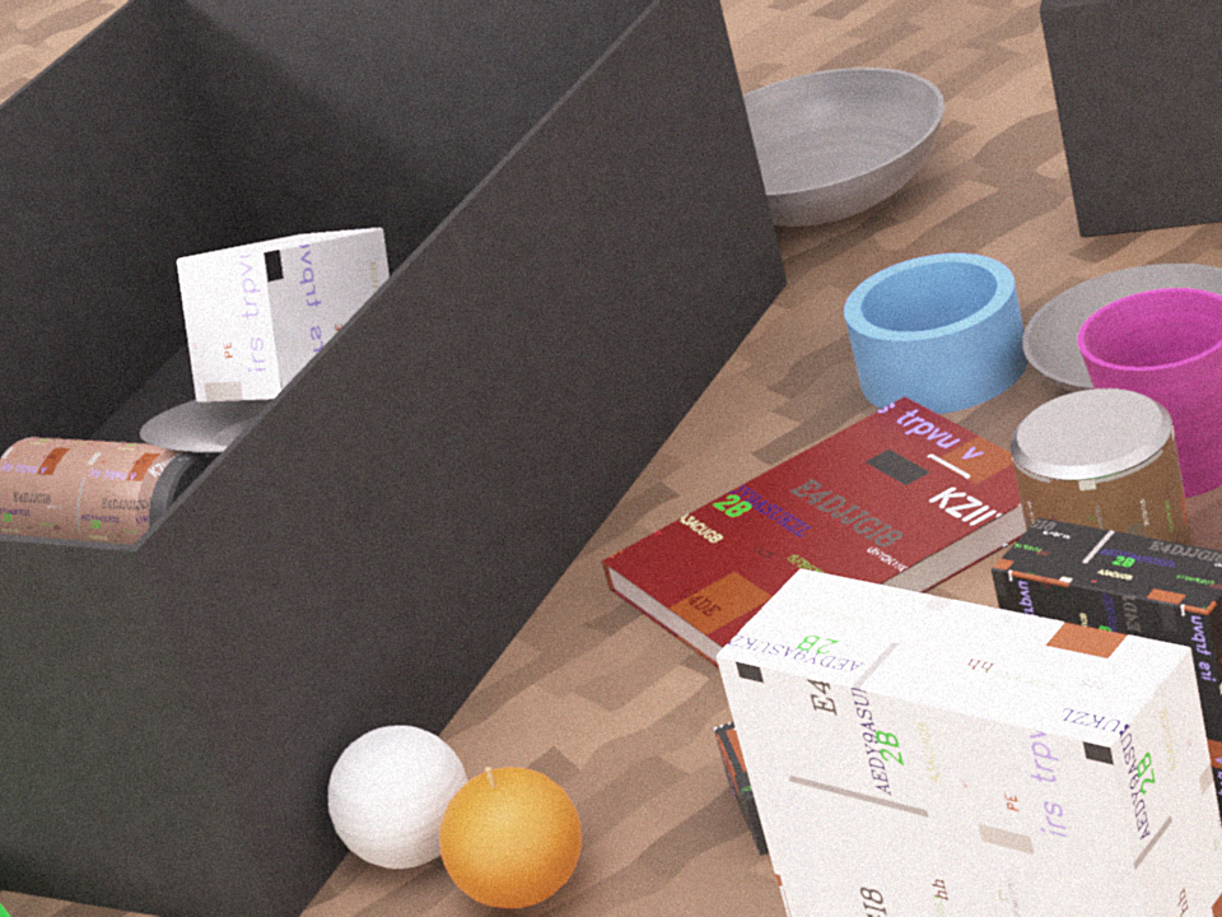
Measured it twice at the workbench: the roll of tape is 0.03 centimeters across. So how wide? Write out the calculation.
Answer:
0.03 centimeters can't be right, so I'll go by the picture.
Depth ≈ 161.4 cm
Edges: (853, 353), (1019, 315)
Apparent size = √((1019 - 853)² + (353 - 315)²) = 170 px
Focal length ≈ 2940 px
Actual size = depth × apparent size / focal length = 161.4 × 170 / 2940 = 9.3 cm
